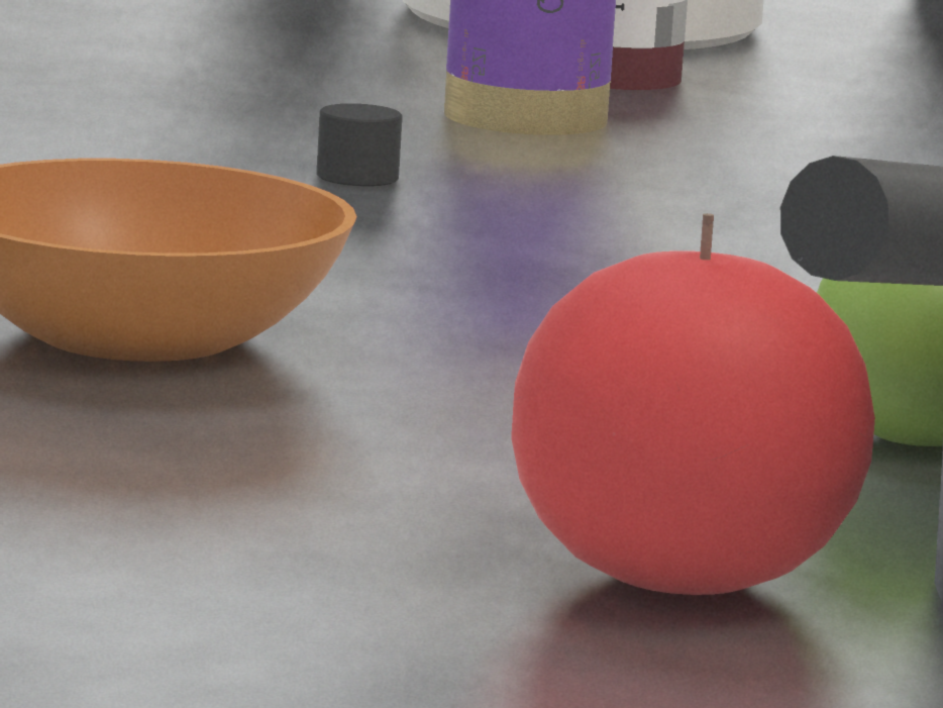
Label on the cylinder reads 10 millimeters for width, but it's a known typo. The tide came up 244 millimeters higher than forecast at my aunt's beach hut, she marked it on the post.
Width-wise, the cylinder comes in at 25 millimeters.
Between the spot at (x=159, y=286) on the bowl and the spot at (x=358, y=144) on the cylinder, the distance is 259 millimeters.
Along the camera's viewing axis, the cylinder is 1418 millimeters out.
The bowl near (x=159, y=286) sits 1166 millimeters from the camera.
